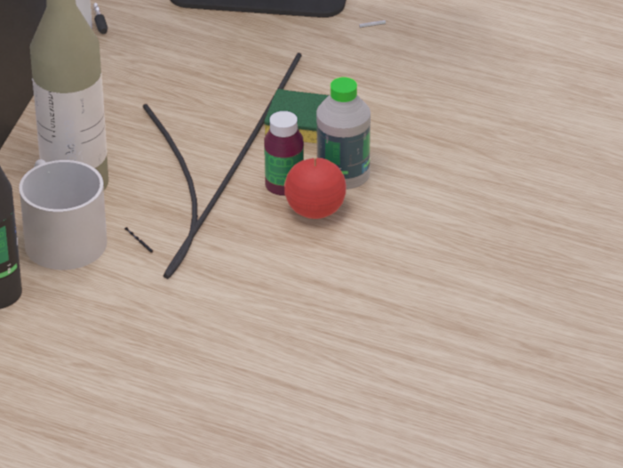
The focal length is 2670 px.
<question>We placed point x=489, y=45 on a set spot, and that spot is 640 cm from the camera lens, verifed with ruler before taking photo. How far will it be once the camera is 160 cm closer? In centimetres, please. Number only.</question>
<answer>480</answer>
